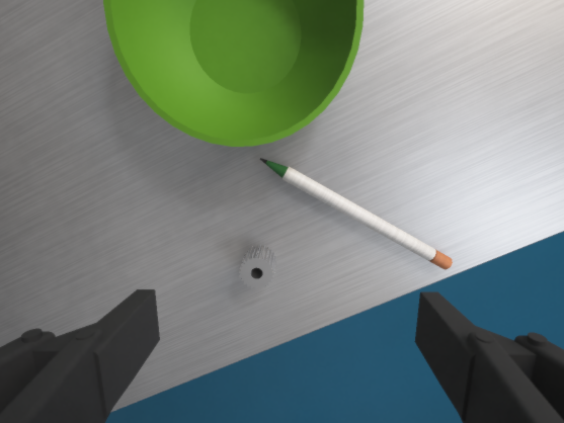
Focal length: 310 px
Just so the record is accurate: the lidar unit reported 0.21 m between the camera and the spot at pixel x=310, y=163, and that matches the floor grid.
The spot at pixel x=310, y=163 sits 0.21 m from the camera.
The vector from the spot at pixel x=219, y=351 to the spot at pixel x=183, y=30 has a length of 0.23 m.
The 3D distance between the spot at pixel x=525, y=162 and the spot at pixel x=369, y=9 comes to 0.14 m.
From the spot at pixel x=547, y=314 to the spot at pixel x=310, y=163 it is 1.38 m.
